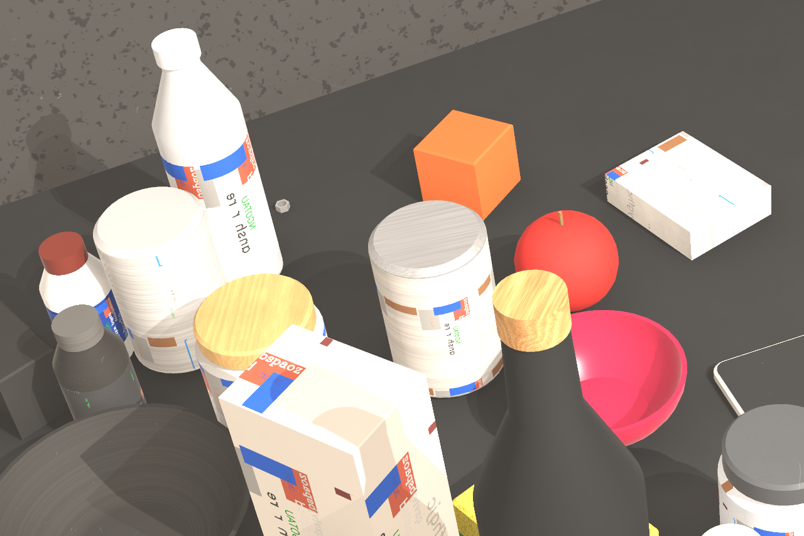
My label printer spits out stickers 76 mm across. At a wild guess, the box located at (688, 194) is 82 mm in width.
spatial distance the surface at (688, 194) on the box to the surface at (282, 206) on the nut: 310 mm
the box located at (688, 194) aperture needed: 95 mm
